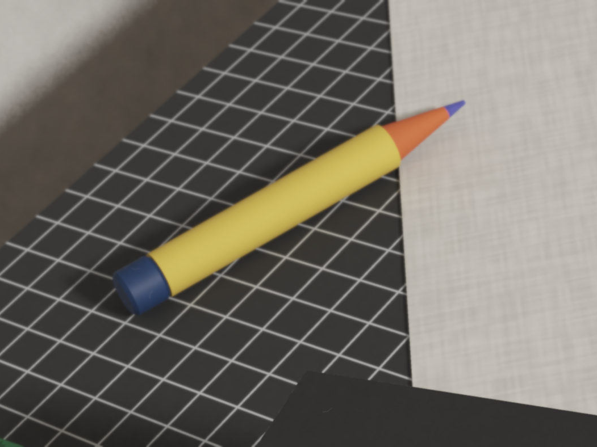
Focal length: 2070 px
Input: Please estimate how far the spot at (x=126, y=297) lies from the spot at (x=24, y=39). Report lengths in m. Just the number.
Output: 0.289
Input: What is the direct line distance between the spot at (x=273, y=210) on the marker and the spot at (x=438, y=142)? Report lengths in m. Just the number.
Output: 0.054
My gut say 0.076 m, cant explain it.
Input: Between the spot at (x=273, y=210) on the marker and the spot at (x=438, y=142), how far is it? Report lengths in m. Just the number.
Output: 0.054
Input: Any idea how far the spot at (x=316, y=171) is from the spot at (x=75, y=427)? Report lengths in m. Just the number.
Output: 0.094
